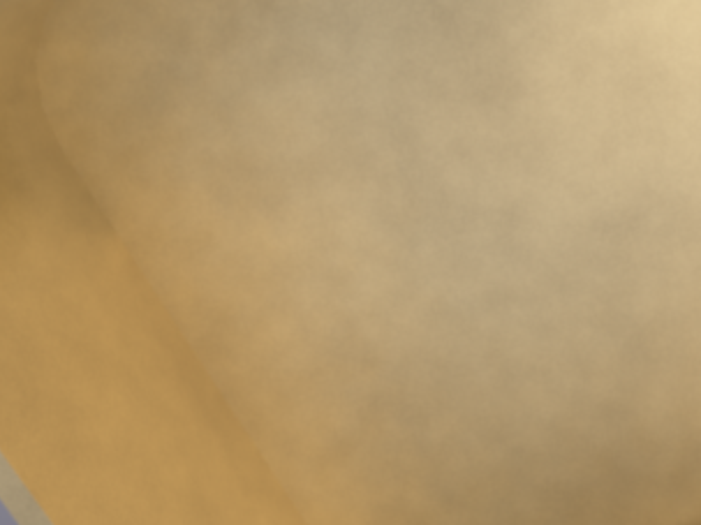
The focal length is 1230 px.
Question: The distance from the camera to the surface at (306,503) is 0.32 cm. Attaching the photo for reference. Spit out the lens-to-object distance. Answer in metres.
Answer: 0.32 cm can't be right. It looks like about 0.318 m.

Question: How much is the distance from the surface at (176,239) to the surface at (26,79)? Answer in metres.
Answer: approx 0.05 m

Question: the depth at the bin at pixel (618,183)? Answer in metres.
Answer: It's roughly 0.277 m from the lens.

